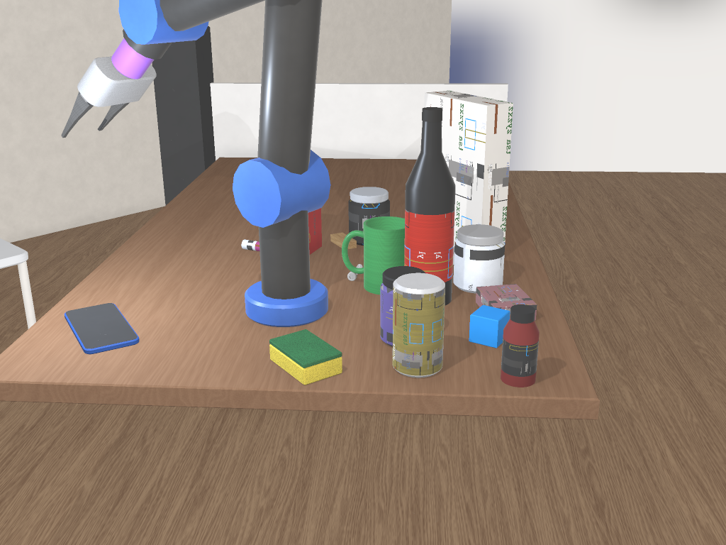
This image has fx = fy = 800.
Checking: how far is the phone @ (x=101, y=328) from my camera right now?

45.3 inches

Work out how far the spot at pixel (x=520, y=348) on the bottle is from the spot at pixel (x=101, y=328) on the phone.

23.5 inches

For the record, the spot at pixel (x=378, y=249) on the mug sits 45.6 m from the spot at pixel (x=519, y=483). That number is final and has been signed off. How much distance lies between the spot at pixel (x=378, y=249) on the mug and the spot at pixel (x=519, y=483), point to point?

About 45.6 inches, going by the photo. Is 45.6 m a typo?

